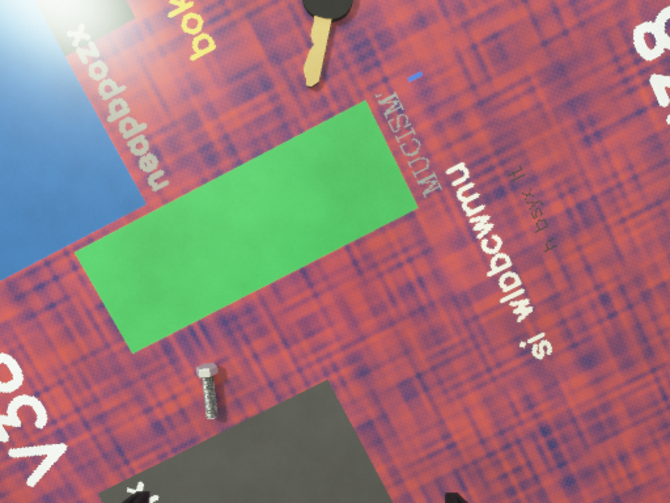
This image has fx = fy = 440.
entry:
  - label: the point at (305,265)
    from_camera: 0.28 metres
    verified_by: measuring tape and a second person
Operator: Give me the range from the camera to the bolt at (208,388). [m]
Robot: 0.278 metres
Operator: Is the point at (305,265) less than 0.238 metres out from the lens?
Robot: No
